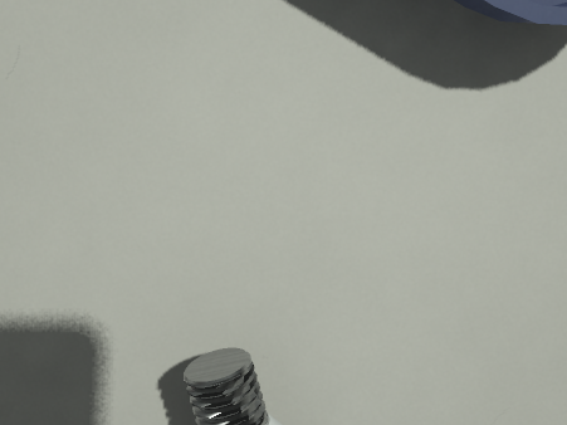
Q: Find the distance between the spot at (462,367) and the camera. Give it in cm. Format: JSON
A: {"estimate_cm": 13.3}
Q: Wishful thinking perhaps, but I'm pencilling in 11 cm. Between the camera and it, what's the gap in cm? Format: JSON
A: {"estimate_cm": 13.3}
